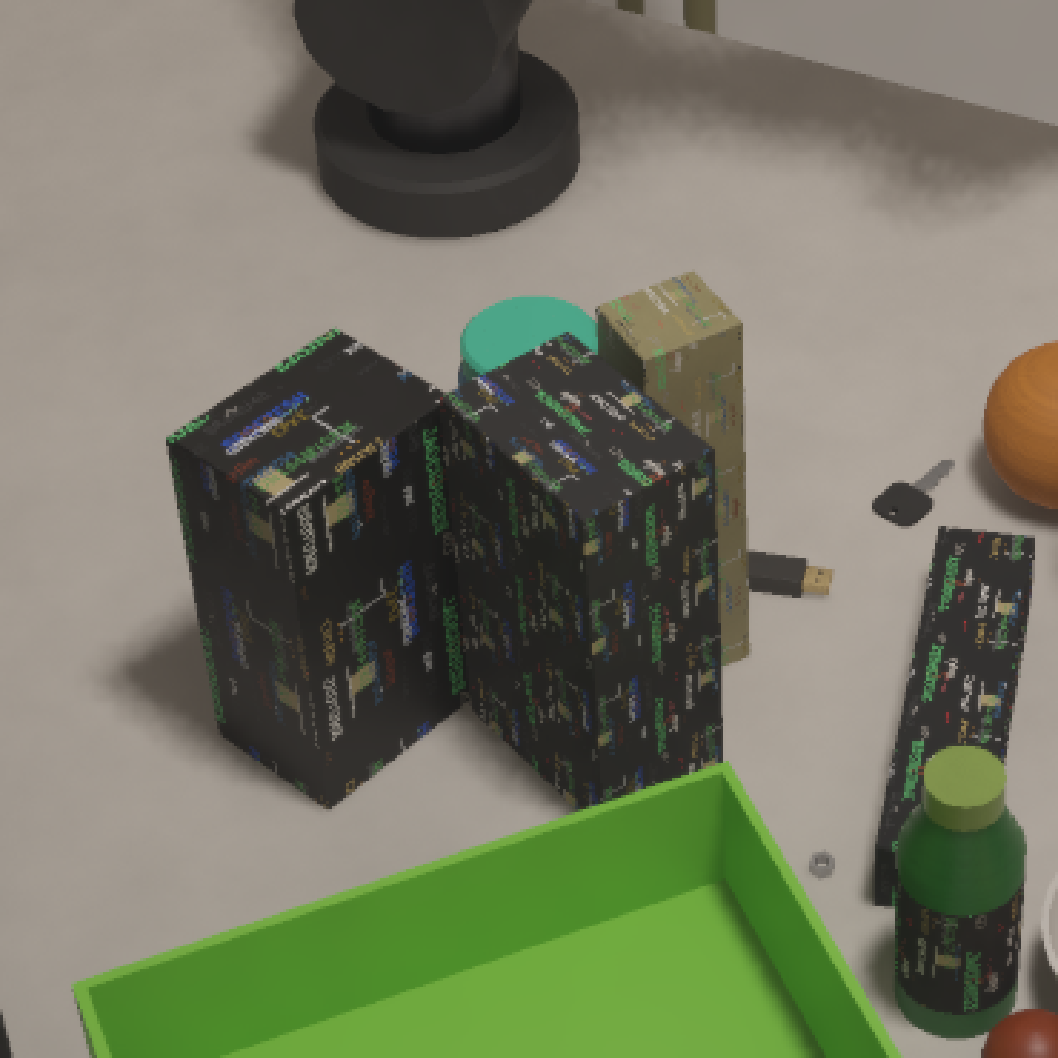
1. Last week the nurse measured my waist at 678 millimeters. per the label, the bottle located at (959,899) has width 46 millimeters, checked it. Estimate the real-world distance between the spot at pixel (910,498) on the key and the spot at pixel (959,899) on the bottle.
309 millimeters
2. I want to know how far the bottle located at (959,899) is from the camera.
1128 millimeters
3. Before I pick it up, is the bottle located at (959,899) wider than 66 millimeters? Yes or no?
no
